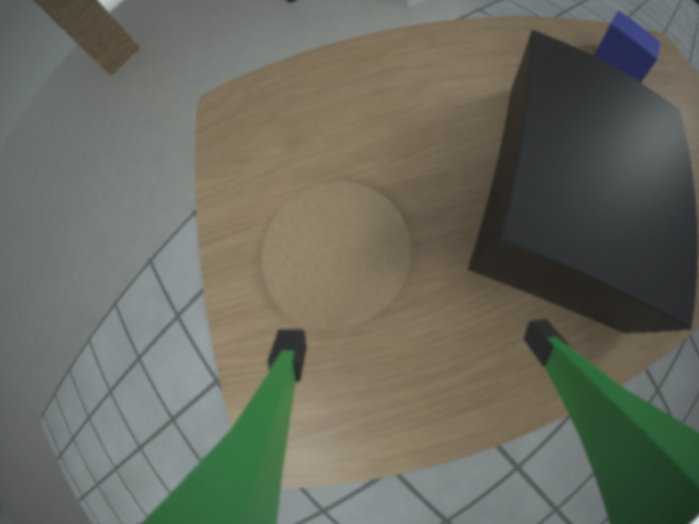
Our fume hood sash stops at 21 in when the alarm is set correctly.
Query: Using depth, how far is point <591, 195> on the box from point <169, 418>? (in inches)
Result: I'd say 11.3 in.
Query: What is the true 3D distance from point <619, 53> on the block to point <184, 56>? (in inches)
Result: I'd say 69.4 in.
